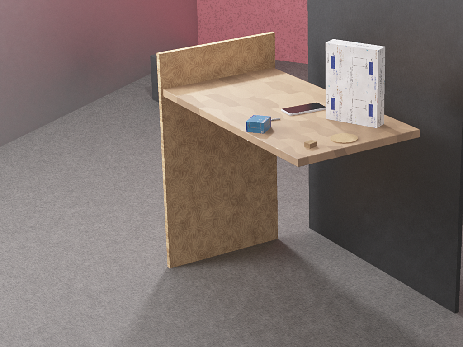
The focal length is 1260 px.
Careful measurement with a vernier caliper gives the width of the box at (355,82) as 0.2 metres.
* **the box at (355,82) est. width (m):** 0.2
